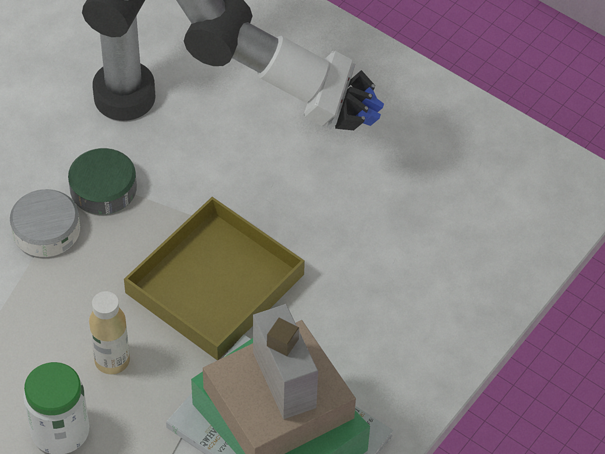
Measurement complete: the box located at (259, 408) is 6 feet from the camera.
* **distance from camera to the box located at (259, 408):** 6 feet
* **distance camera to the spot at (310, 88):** 7 feet
